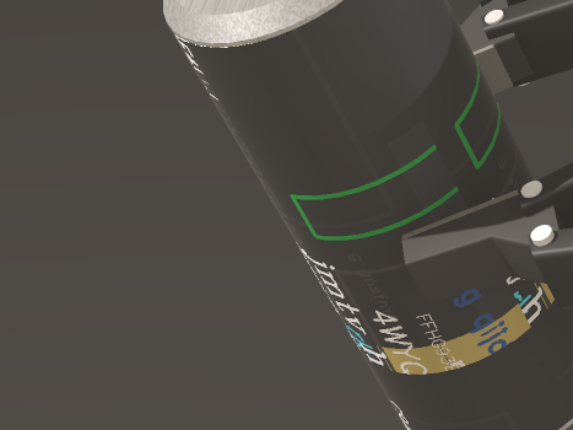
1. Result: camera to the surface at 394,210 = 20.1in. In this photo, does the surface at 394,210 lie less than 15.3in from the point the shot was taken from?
no
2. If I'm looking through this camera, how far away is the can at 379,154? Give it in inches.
19.8in
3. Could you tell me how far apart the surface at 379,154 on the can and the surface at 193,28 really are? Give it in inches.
1.8in
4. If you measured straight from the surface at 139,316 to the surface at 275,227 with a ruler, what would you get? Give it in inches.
5.1in
